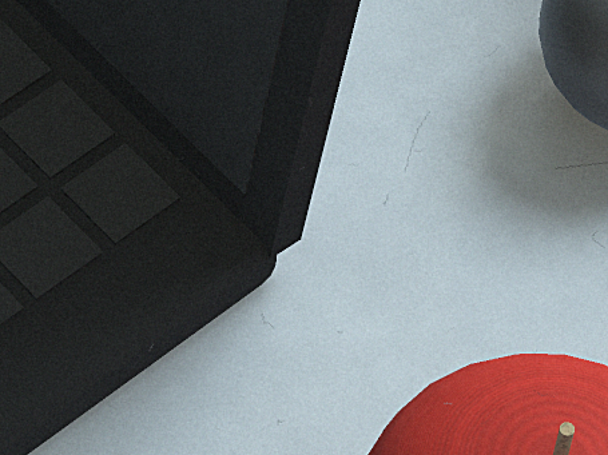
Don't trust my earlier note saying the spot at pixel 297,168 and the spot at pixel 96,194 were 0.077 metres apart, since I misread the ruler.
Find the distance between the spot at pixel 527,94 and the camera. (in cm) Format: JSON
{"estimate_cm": 68.3}
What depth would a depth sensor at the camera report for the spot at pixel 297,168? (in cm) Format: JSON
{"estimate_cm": 62.7}
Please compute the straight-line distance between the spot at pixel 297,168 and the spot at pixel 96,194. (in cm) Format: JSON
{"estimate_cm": 4.4}
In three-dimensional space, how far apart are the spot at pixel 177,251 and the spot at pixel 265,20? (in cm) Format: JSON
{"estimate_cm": 5.8}
